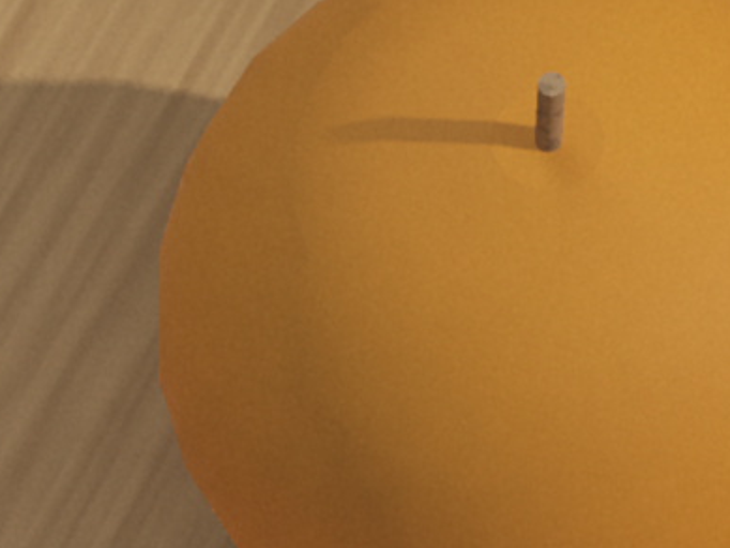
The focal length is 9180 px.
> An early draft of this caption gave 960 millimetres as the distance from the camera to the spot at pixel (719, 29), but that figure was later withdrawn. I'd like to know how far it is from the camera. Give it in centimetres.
84.5 centimetres
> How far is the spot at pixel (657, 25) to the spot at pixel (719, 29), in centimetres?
0.6 centimetres
